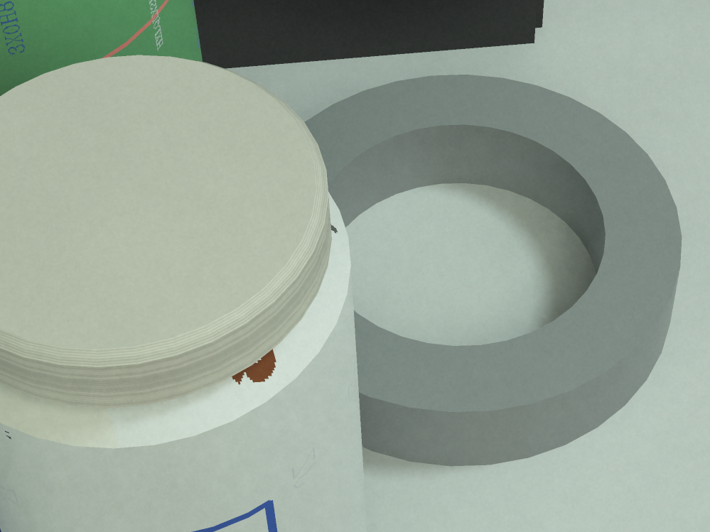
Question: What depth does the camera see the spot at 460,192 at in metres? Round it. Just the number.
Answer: 0.48

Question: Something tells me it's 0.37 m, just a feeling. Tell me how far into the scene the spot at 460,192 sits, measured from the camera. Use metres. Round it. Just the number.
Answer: 0.48

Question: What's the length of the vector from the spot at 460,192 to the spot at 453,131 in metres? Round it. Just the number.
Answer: 0.02

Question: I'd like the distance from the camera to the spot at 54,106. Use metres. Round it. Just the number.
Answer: 0.29

